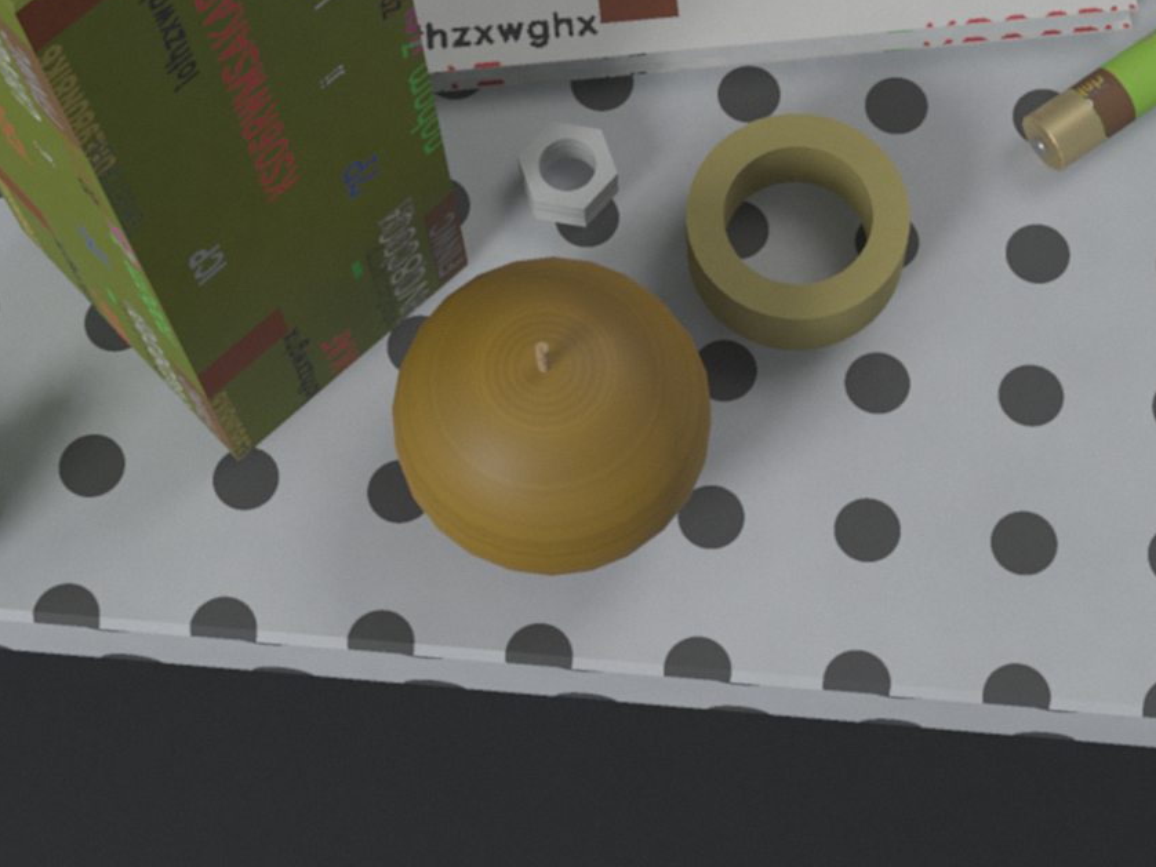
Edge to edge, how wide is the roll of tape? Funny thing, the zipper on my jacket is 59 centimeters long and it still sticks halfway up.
4.7 centimeters
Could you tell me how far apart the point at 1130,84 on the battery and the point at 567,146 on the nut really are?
12.4 centimeters
